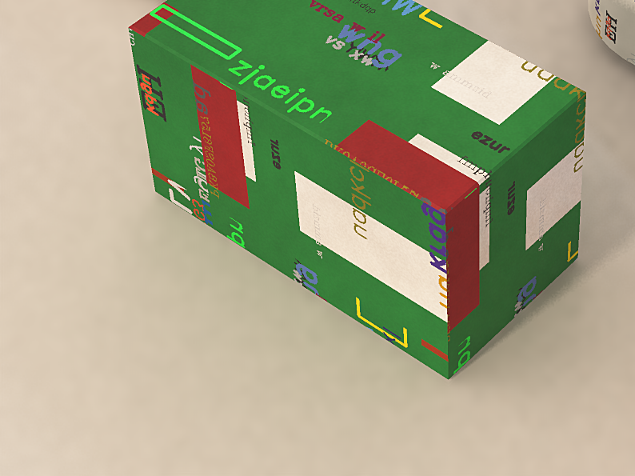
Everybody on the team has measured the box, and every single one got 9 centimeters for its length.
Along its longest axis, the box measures 9 centimeters.
